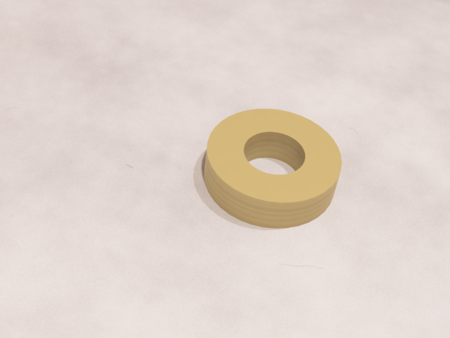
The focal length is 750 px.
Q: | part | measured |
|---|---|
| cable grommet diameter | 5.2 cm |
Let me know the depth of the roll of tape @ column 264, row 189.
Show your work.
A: Actual size ≈ 6.8 cm
Opposite edges: (205, 161), (339, 176)
Apparent size = √((339 - 205)² + (176 - 161)²) = 135 px
Depth = focal length × actual size / apparent size = 750 × 6.8 / 135 = 37.8 cm
